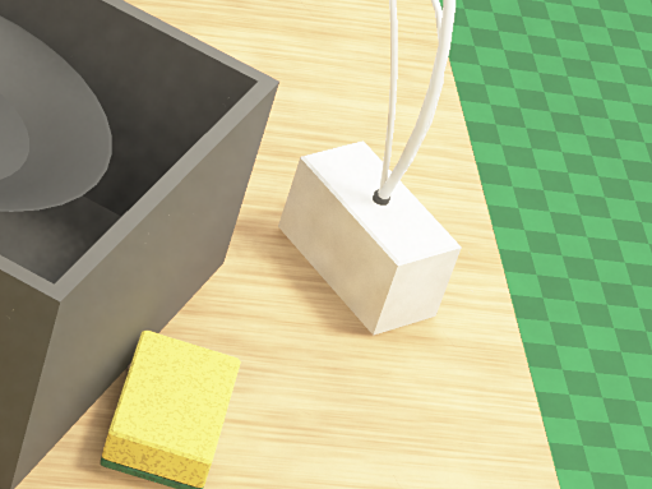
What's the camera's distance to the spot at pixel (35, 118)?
2 m

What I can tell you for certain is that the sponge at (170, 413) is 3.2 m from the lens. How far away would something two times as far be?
6.4 m

